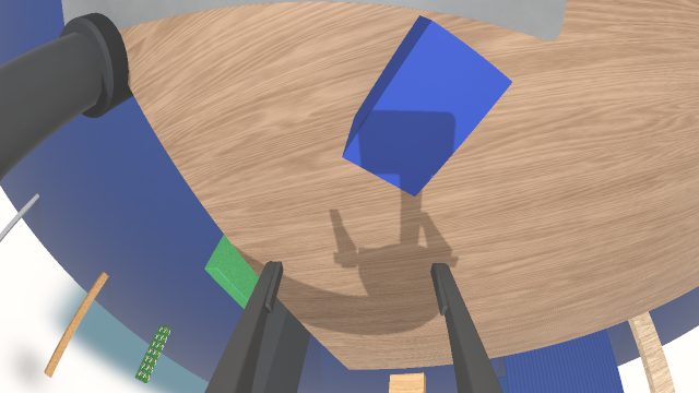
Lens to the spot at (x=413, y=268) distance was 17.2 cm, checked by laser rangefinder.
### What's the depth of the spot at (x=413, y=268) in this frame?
17.2 cm

